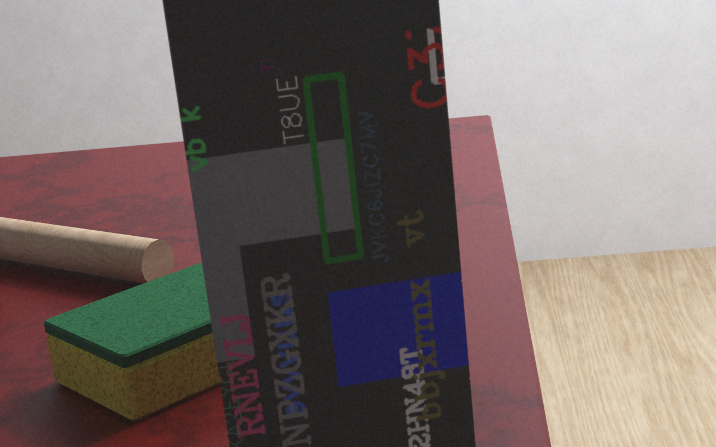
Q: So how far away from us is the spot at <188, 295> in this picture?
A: 55.1 cm
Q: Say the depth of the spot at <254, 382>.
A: 28.7 cm
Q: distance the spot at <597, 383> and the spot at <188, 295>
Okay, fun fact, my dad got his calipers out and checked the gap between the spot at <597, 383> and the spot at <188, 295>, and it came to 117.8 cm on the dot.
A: 117.8 cm
